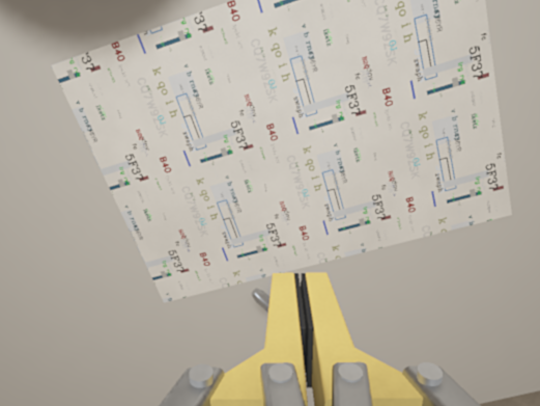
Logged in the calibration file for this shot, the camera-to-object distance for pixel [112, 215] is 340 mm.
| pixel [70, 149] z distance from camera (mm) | 320 |
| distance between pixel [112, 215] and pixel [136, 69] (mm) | 118 |
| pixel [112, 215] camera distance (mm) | 340 |
